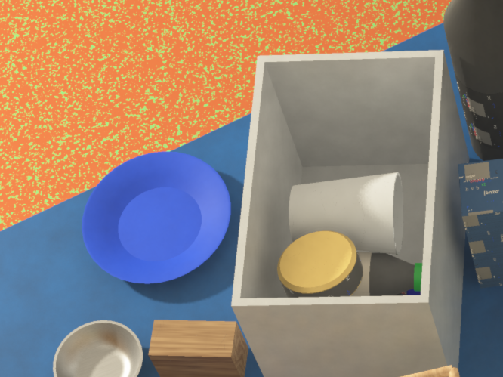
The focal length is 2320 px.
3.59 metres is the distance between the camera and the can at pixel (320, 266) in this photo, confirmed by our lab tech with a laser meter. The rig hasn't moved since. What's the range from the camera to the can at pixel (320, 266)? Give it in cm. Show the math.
Distance from the camera = 359.0 cm (given)
Answer: 359.0 cm
